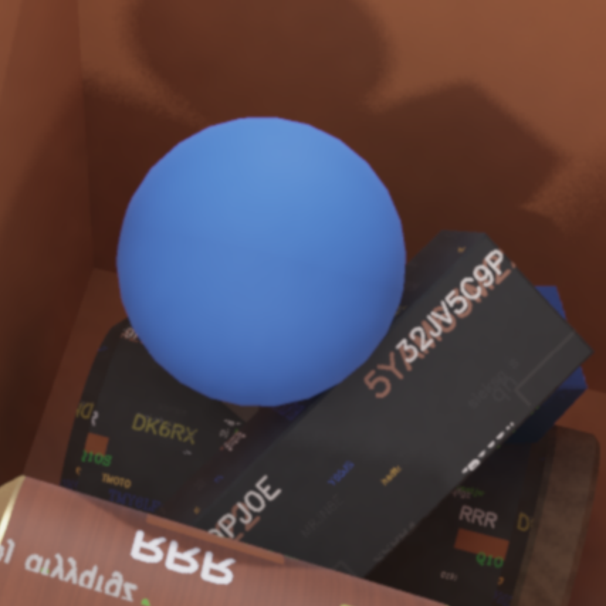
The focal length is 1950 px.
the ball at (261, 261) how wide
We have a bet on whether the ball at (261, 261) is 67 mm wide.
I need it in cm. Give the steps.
Depth ≈ 44.2 cm
Opposite edges: (118, 261), (403, 261)
Span in pixels = 403 − 118 = 285 px
True span = depth × span in pixels ÷ focal length = 44.2 × 285 ÷ 1950 = 6.5 cm
